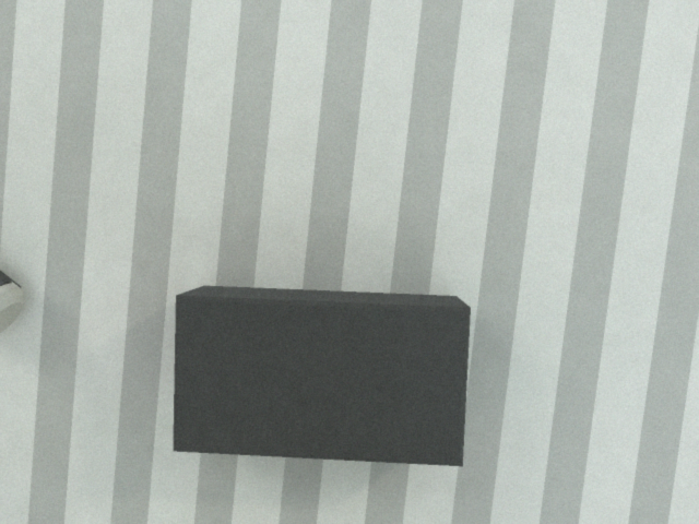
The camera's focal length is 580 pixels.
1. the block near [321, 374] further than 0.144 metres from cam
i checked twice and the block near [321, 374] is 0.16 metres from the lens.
Yes.
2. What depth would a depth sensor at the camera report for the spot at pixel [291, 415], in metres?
0.161 metres.
